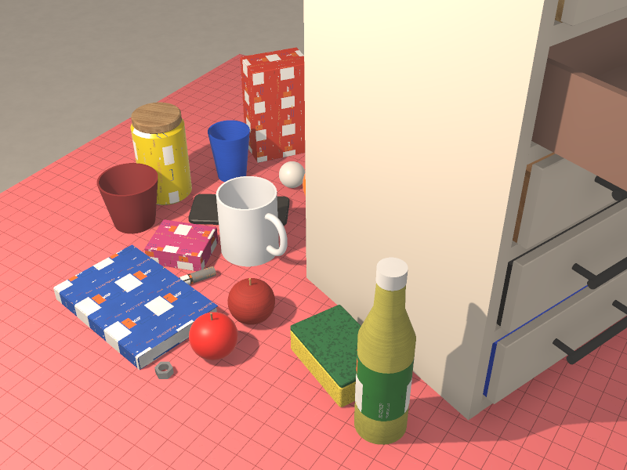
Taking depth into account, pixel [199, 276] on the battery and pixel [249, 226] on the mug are 98 millimeters apart.
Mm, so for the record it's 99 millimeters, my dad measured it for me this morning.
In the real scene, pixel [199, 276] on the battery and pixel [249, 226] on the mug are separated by 99 millimeters, point to point.
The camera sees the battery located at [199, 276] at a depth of 1096 millimeters.
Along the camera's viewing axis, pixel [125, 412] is 919 millimeters out.
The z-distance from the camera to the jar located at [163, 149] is 1185 millimeters.
